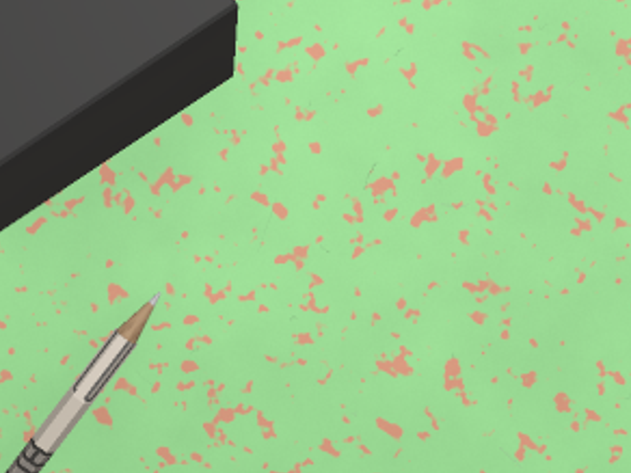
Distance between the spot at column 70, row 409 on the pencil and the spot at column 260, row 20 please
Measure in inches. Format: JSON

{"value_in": 5.3}

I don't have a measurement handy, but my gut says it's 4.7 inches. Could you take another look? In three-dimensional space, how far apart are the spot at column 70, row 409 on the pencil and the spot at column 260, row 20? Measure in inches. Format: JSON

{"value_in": 5.3}

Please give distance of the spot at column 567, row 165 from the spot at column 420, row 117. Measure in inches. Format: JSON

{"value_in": 1.9}

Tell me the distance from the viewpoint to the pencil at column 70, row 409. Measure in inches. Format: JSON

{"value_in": 8.4}

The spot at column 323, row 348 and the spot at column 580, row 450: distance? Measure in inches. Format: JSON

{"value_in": 3.6}

